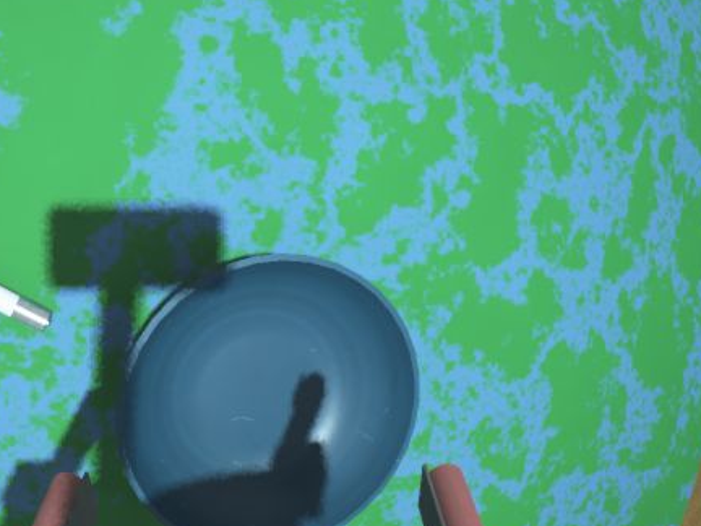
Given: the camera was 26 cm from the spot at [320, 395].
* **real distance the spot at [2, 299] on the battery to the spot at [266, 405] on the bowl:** 11.3 cm
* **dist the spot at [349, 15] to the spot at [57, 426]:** 20.5 cm
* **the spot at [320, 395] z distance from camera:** 26 cm
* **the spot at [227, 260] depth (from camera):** 24 cm
